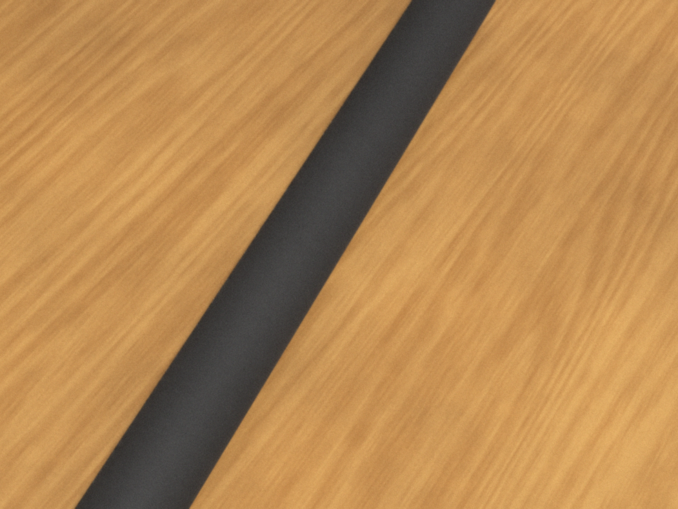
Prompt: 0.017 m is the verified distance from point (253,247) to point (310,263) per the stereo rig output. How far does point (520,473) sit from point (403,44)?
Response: 0.148 m.

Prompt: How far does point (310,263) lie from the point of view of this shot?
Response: 0.537 m.

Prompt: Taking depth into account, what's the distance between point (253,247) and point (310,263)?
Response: 0.017 m.

